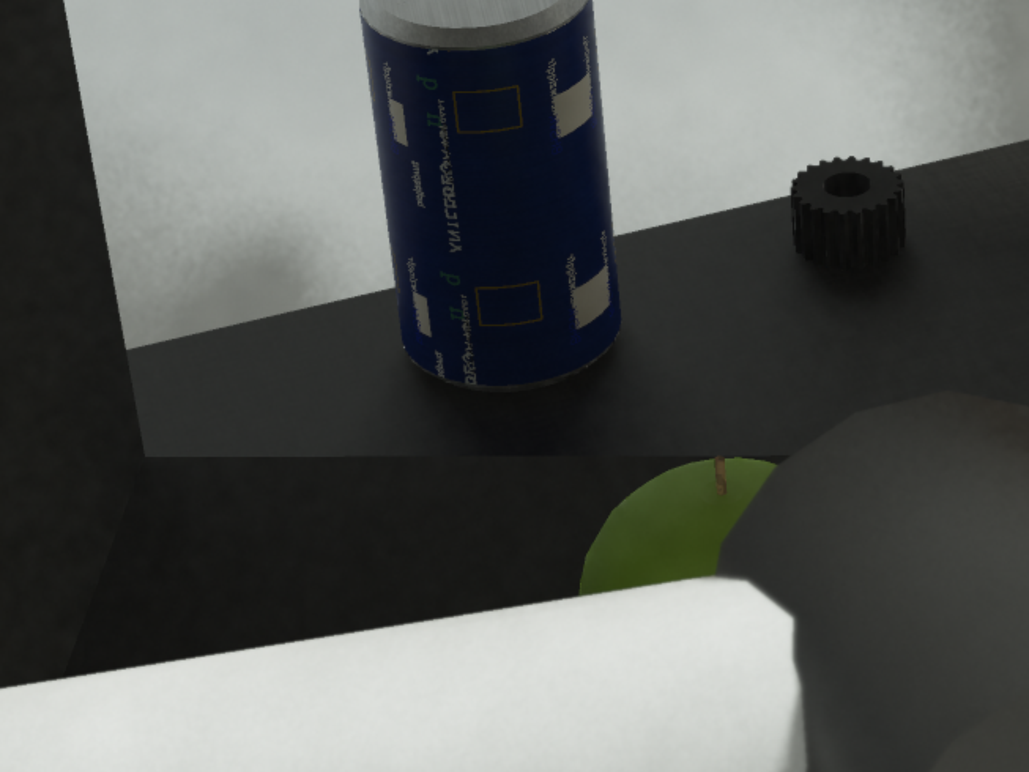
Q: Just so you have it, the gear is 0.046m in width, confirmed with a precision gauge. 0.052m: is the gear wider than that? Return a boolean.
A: false
